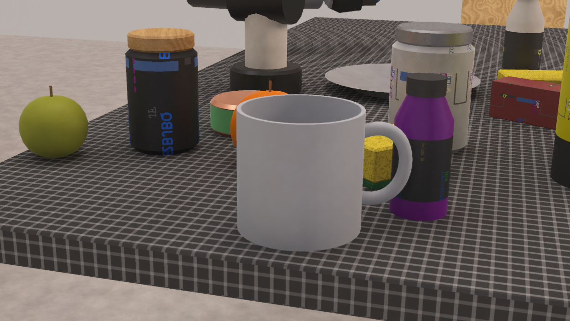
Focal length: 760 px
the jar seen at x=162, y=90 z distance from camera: 70.3 cm
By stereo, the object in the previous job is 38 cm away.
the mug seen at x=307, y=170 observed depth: 50.2 cm
